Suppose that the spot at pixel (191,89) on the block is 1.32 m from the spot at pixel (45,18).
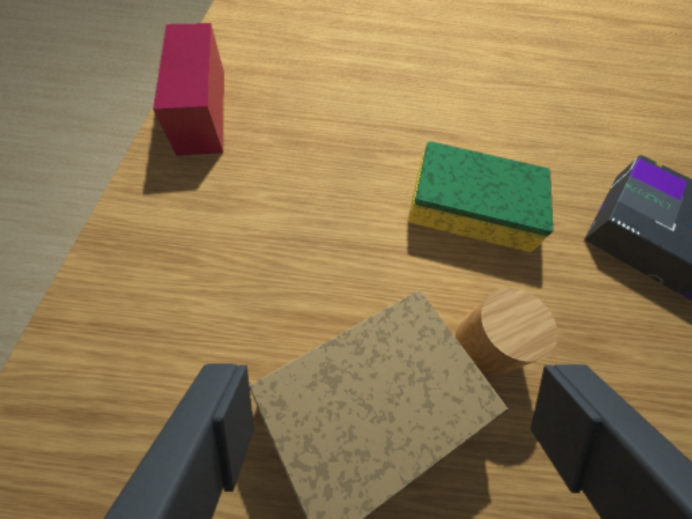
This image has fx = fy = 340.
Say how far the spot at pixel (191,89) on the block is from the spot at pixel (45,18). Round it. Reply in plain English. Straight-line distance, the spot at pixel (191,89) on the block to the spot at pixel (45,18): 1.32 m.
